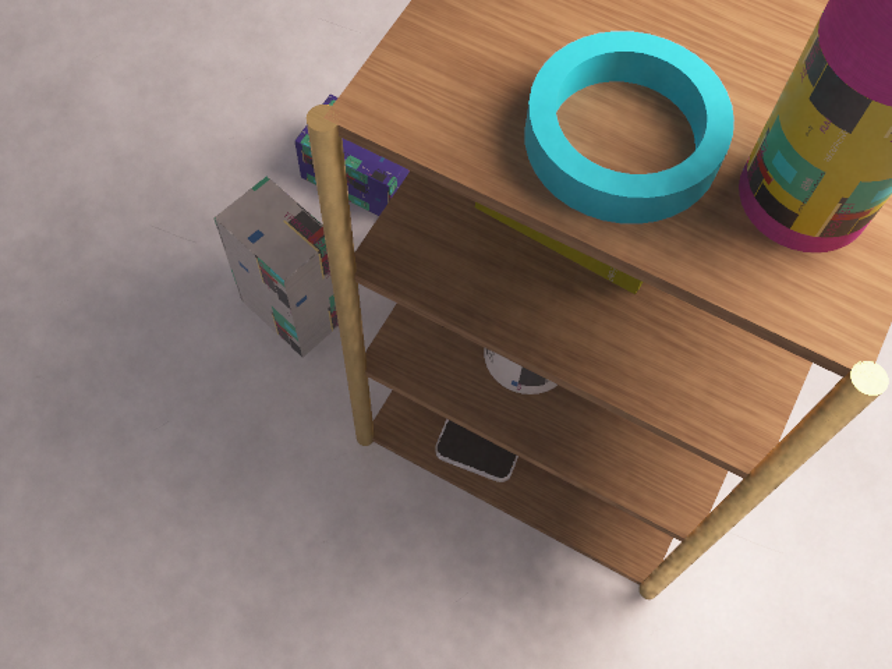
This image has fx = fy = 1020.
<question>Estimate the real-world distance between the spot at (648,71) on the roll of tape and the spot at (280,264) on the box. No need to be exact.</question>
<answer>0.43 m</answer>
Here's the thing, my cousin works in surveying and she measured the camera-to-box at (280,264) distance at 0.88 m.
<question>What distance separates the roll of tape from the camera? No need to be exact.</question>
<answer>0.54 m</answer>
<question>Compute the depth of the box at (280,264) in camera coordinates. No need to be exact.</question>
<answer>0.88 m</answer>
